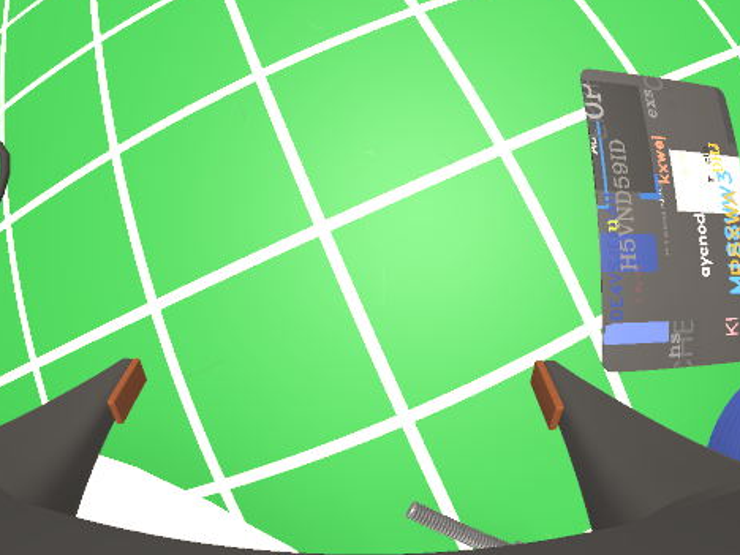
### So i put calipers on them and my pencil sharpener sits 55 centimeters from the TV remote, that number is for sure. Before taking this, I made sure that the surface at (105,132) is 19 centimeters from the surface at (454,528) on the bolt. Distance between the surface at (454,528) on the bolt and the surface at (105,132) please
19 centimeters

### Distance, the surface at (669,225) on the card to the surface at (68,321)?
about 21.9 centimeters

